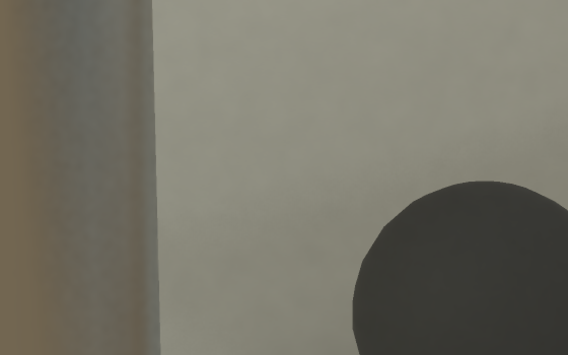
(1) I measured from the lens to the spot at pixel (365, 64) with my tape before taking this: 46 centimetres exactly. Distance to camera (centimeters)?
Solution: 46 centimetres
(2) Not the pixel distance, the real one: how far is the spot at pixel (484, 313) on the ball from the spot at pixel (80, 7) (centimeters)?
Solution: 14.1 centimetres
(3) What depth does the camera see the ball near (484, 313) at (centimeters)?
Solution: 35.3 centimetres
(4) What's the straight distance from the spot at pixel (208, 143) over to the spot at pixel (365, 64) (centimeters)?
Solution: 3.3 centimetres
